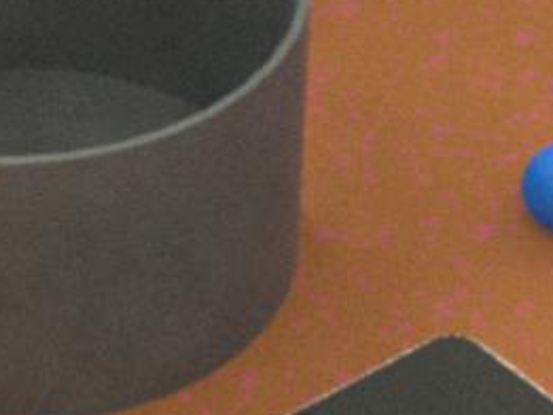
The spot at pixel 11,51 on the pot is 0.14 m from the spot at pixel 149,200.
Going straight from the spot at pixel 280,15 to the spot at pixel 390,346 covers 0.08 m.
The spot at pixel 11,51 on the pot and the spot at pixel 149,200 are 0.14 m apart.
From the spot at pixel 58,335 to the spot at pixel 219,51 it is 0.12 m.
